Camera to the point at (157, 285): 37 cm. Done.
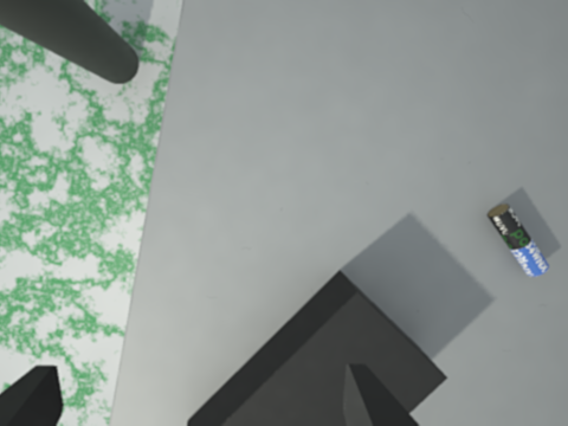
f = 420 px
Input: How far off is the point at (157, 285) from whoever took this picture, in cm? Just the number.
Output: 37
